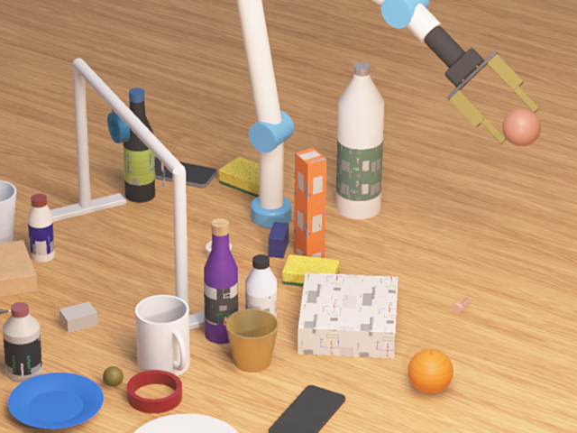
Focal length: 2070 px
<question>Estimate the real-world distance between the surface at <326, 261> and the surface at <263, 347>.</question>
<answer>~34 cm</answer>
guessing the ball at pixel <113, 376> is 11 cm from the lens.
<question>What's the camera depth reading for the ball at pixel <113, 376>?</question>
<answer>~352 cm</answer>
